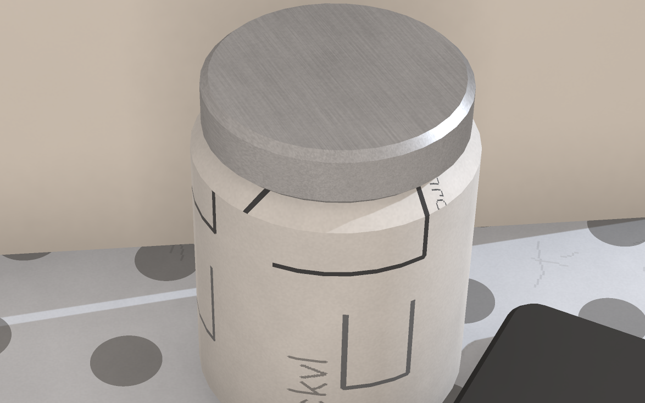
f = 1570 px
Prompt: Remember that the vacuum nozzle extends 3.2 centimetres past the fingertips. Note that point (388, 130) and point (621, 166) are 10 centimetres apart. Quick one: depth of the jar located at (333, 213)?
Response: ~25.8 centimetres

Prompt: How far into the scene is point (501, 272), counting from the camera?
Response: ~33.5 centimetres

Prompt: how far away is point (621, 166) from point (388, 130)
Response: 10 centimetres

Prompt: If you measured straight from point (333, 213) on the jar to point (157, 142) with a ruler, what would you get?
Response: ~7.5 centimetres

